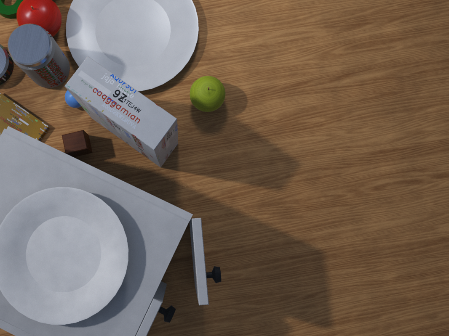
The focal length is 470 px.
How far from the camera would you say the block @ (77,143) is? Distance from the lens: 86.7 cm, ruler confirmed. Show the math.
Distance from the camera ≈ 86.7 cm (as stated)
Answer: 86.7 cm
